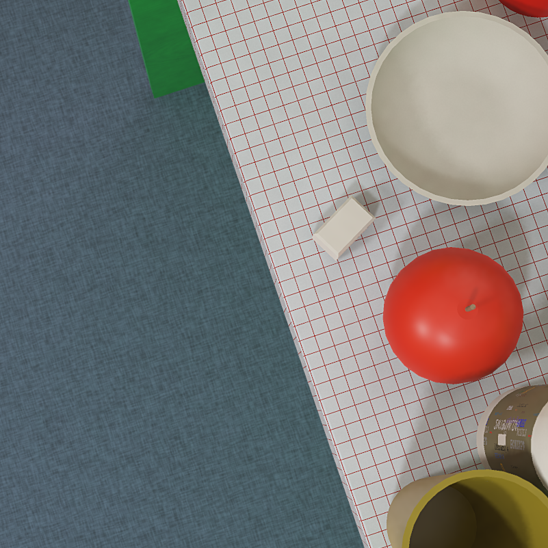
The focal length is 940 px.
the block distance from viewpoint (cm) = 50.3
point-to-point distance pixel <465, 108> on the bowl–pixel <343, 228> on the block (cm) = 9.8
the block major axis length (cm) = 3.1
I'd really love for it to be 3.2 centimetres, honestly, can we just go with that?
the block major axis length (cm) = 3.1
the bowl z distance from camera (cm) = 52.1
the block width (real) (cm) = 1.8
